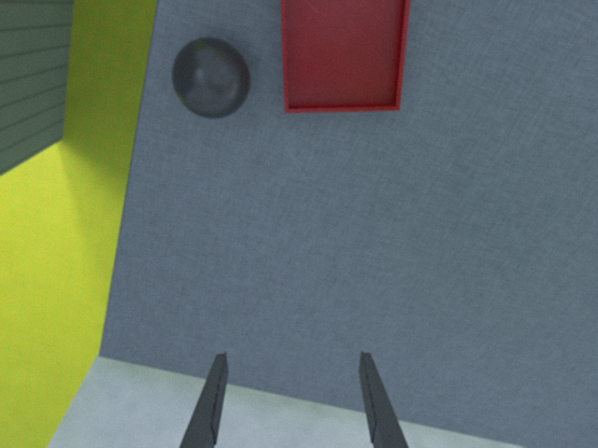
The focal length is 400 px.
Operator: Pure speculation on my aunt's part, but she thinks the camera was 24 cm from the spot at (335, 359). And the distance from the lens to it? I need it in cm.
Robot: about 55.7 centimetres
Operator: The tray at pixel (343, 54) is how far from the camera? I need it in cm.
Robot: about 36.7 centimetres
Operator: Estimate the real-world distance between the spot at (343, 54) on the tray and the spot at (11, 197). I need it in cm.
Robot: about 114.6 centimetres
